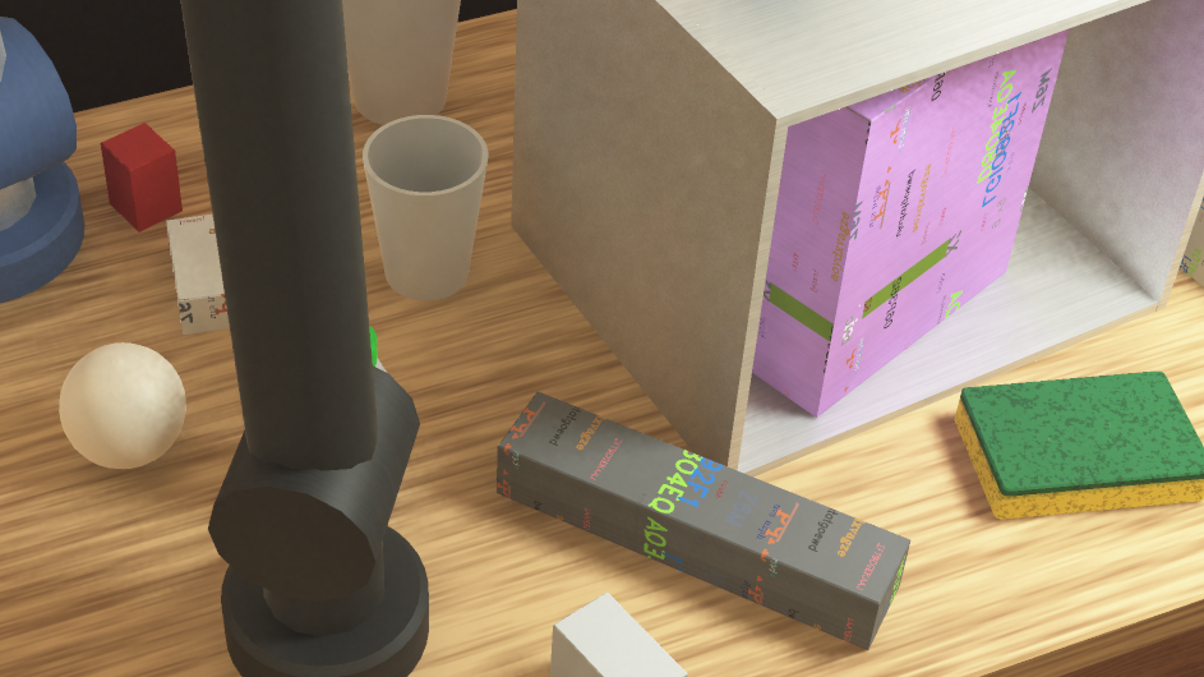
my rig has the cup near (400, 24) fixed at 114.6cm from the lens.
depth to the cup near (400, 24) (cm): 114.6
